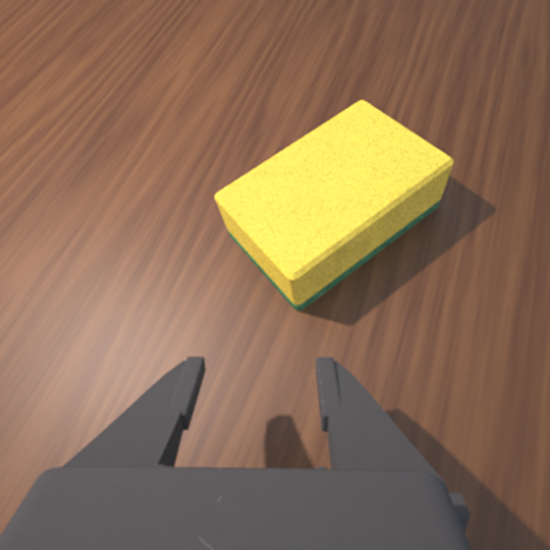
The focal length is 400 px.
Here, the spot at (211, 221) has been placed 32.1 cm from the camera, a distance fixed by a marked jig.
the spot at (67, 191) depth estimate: 36 cm.
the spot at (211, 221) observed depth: 32.1 cm.
